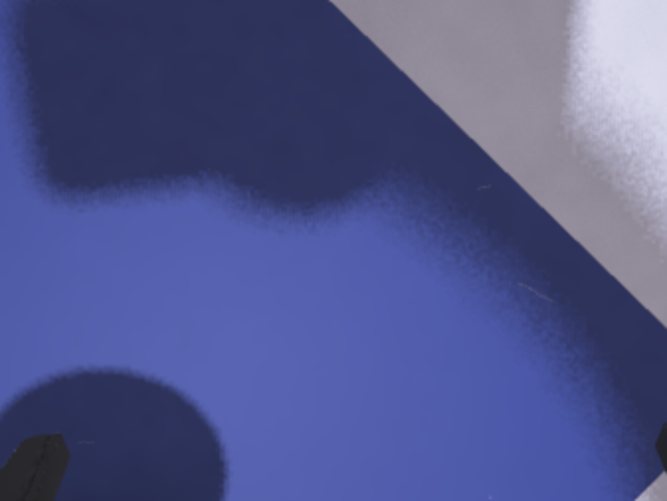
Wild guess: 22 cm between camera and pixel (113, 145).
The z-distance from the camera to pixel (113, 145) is 22.5 cm.
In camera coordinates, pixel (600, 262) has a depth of 25.8 cm.
